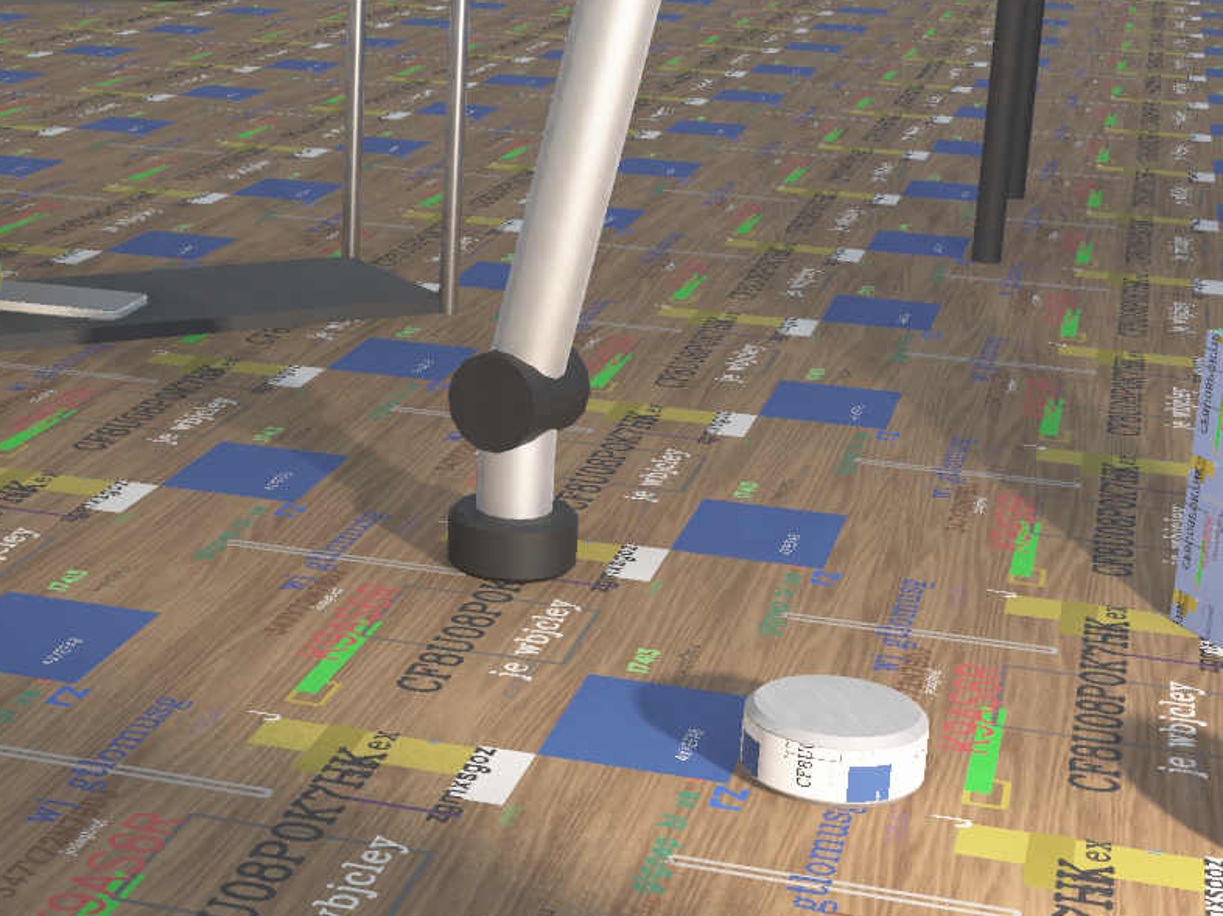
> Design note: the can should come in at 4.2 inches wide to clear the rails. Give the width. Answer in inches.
3.2 inches
